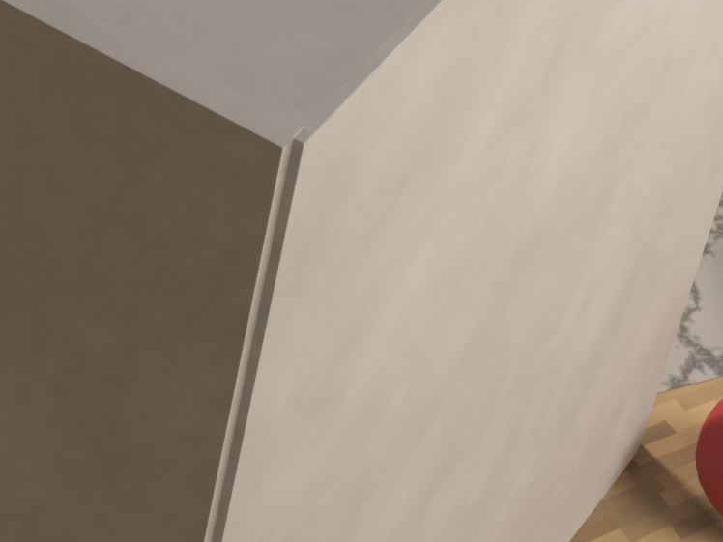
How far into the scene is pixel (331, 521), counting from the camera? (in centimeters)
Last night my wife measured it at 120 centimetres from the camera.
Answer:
120 centimetres
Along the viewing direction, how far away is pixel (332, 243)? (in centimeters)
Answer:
approx. 104 centimetres
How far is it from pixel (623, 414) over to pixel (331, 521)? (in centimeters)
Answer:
approx. 42 centimetres
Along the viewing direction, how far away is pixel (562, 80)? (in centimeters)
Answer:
approx. 119 centimetres
